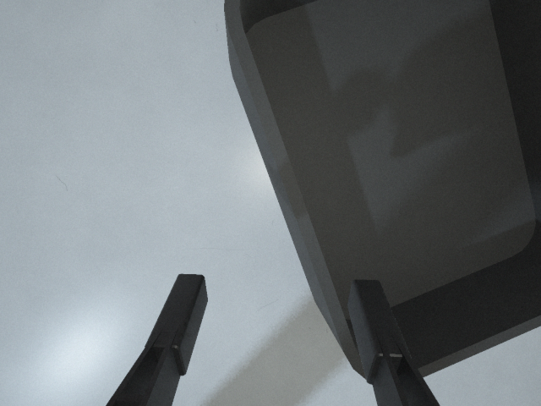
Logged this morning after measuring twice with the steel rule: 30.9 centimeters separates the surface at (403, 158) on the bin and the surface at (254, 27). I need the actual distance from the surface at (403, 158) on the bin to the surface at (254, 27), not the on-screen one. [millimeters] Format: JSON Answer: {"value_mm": 309}
